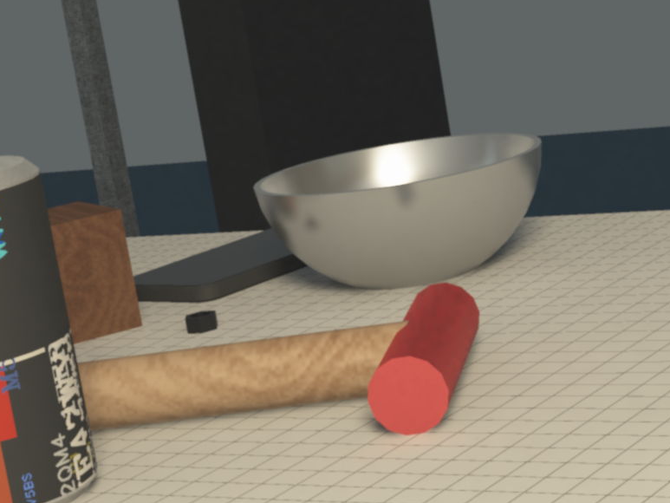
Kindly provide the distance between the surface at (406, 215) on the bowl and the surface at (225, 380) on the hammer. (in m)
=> 0.17
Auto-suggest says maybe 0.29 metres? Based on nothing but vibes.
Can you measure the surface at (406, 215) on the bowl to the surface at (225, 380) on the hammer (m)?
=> 0.17
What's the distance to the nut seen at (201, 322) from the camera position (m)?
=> 0.924
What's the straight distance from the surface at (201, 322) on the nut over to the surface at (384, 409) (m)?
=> 0.225
